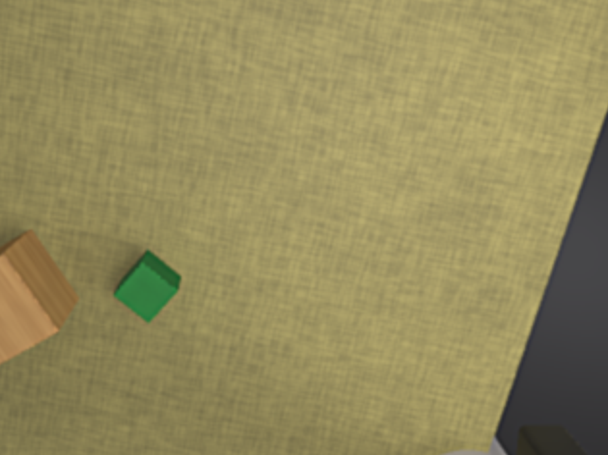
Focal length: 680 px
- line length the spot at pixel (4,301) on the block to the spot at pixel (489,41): 30.7 centimetres
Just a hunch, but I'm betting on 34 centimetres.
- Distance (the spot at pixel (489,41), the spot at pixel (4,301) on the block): 30.7 centimetres
